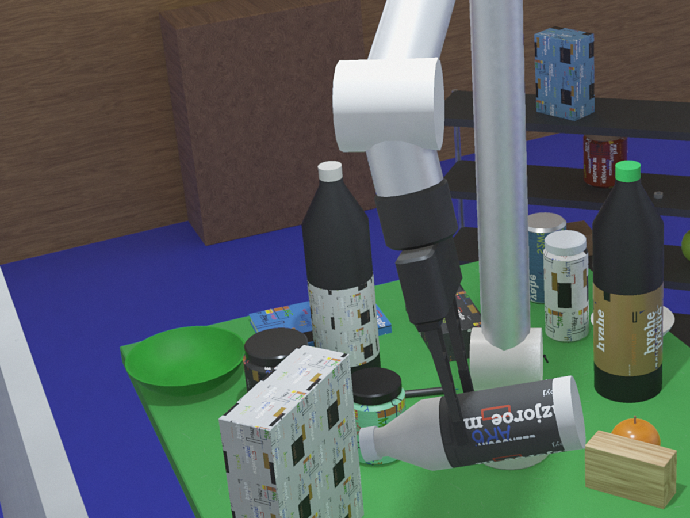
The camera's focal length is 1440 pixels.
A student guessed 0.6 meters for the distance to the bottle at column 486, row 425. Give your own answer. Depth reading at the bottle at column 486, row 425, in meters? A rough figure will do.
Around 1.2 meters

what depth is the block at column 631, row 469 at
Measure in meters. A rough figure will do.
Around 1.6 meters

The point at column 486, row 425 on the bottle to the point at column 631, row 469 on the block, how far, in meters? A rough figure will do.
Around 0.5 meters

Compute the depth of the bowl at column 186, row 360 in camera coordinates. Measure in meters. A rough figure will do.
Around 2 meters

